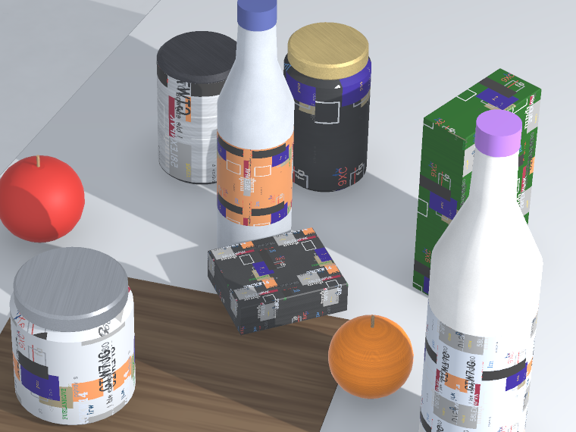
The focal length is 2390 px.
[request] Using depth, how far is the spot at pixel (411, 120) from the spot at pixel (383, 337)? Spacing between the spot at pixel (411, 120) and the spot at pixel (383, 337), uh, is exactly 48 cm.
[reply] The spot at pixel (411, 120) and the spot at pixel (383, 337) are 48 cm apart.
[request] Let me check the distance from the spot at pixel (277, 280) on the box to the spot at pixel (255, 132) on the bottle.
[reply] The segment joining the spot at pixel (277, 280) on the box and the spot at pixel (255, 132) on the bottle has a length of 15 cm.
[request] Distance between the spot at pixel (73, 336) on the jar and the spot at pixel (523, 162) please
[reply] The spot at pixel (73, 336) on the jar and the spot at pixel (523, 162) are 51 cm apart.
